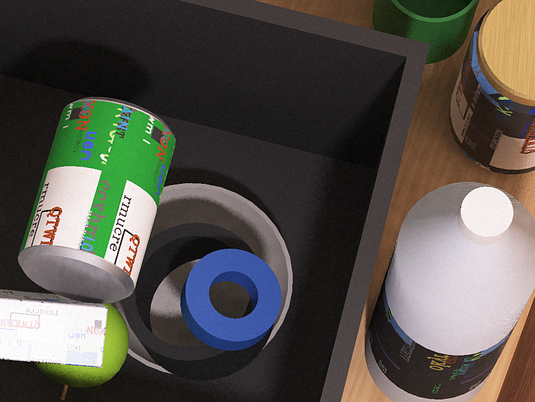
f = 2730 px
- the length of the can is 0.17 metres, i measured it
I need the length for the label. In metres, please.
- 0.17 metres
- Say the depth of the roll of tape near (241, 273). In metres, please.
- around 2.33 metres
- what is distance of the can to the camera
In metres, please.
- around 2.21 metres
